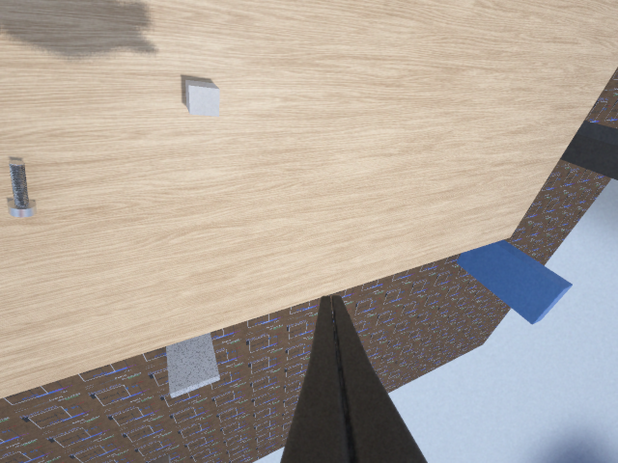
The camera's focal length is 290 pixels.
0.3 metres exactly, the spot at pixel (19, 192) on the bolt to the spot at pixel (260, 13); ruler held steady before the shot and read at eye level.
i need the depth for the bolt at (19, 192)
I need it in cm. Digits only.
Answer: 28.2
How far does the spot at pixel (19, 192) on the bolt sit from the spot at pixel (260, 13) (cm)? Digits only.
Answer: 30
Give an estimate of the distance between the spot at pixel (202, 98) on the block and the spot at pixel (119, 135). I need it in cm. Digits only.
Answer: 9.9
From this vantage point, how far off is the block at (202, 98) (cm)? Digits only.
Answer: 29
